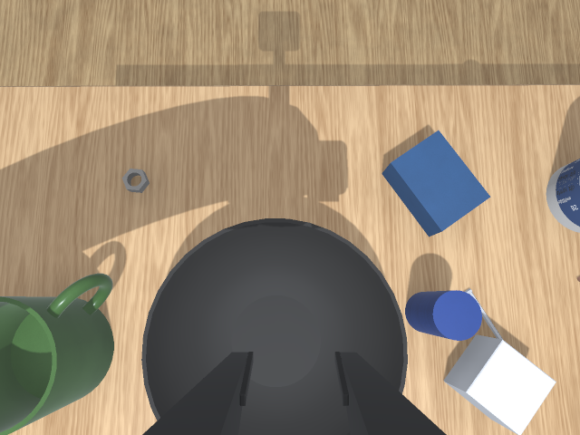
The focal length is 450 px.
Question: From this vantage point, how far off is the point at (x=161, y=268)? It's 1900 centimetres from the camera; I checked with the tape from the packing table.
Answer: That 1900 centimetres doesn't fit this picture. I'd estimate 40.1 centimetres.

